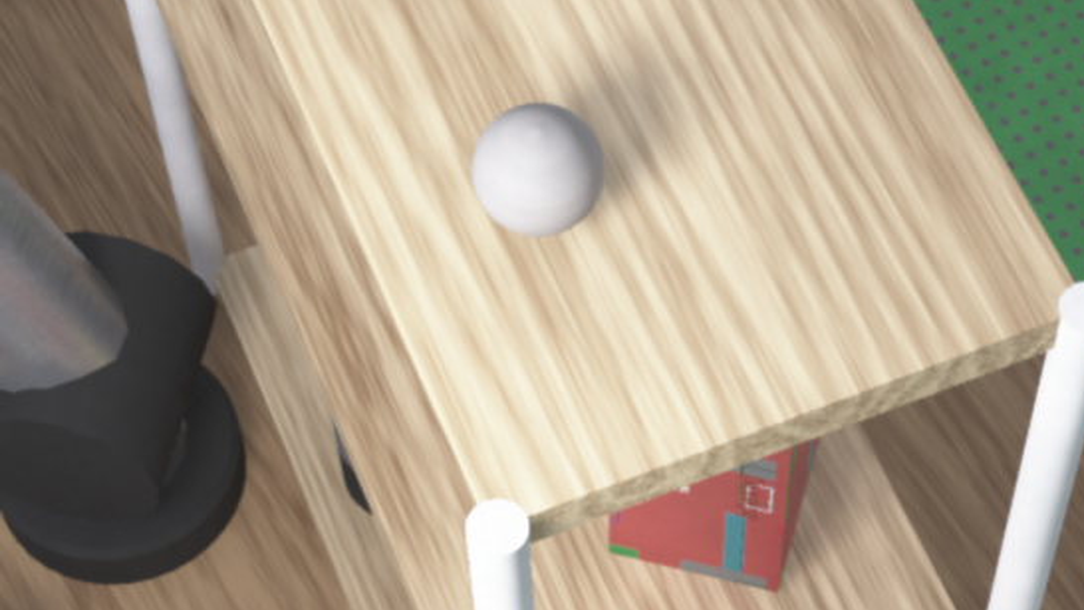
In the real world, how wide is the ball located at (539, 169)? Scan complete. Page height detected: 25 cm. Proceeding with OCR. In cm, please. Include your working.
Depth ≈ 88.5 cm
Edges: (473, 169), (604, 169)
Apparent size = 604 - 473 = 131 px
Focal length ≈ 3010 px
Real size = depth · apparent size / focal length = 88.5 · 131 / 3010 = 3.9 cm
